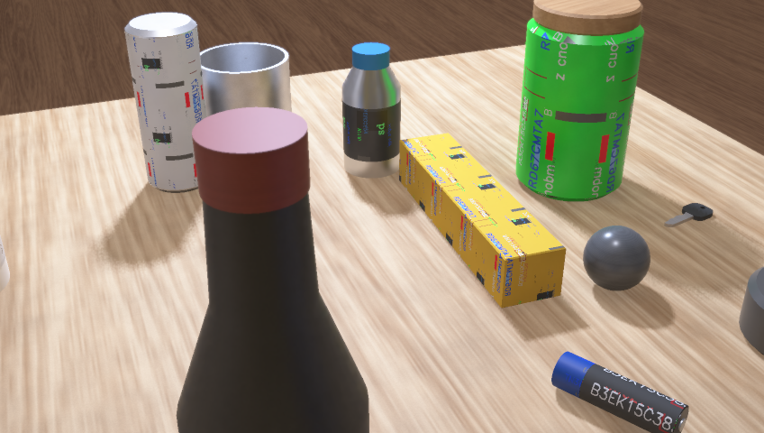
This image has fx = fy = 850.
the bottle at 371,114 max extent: 4.3 inches
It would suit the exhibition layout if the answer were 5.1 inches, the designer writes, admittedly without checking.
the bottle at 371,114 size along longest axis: 4.3 inches
